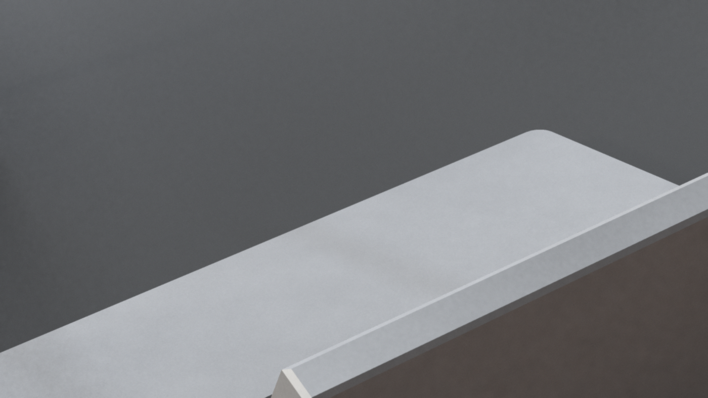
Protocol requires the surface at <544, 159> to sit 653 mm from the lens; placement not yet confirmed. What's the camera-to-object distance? about 775 mm
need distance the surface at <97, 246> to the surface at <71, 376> about 119 mm
